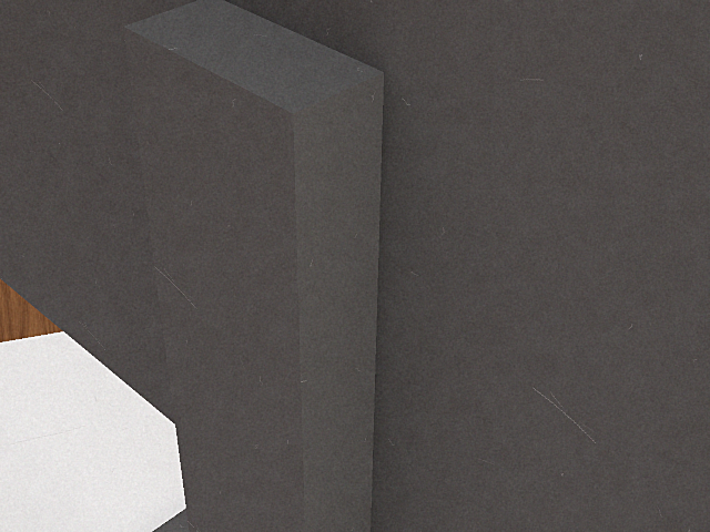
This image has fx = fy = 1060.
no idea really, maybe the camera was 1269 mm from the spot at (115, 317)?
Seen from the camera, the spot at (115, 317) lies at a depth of 370 mm.
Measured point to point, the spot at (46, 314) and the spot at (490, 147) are 264 mm apart.
